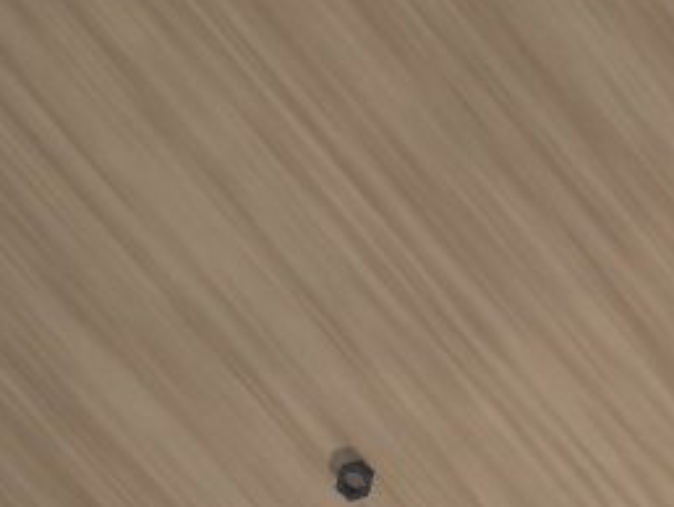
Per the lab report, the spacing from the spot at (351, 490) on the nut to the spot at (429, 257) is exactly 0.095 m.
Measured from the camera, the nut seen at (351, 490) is 0.355 m away.
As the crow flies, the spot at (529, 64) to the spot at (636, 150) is 0.049 m.
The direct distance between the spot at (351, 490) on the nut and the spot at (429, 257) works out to 0.095 m.
